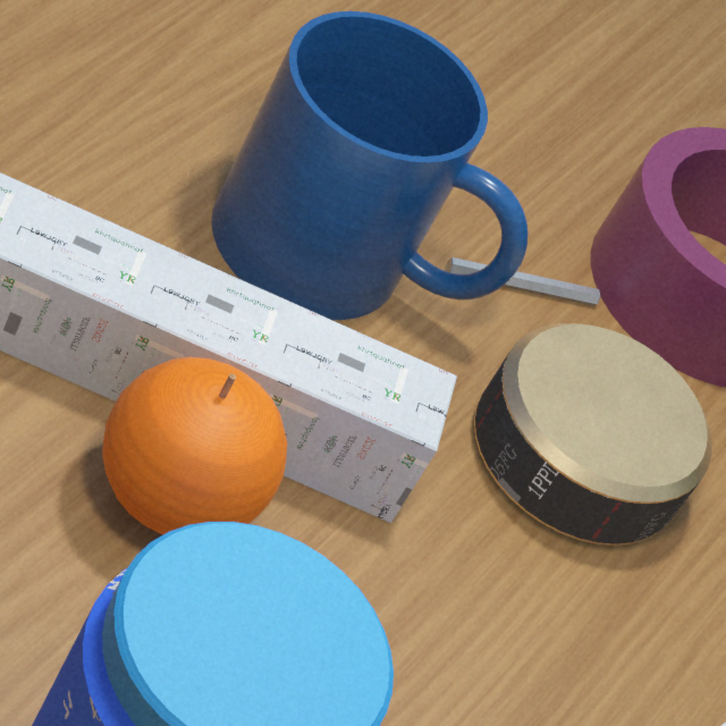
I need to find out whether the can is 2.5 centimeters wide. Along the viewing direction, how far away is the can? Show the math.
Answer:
True size ≈ 8.3 cm
Edge pixels: (498, 371), (687, 497)
Size in pixels = √((687 - 498)² + (497 - 371)²) = 227 px
Focal length ≈ 2430 px
Depth = focal length · true size / size in pixels = 2430 · 8.3 / 227 = 88.9 cm
